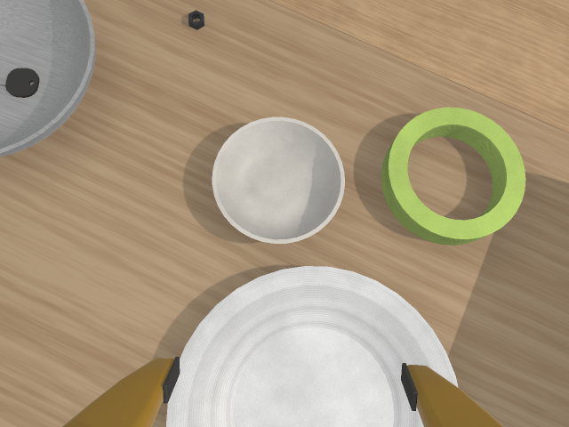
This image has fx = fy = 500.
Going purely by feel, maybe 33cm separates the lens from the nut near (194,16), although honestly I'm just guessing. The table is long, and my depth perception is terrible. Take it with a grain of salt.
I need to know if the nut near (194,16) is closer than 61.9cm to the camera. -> yes
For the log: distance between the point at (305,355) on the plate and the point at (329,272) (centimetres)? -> It comes to 6.2cm.
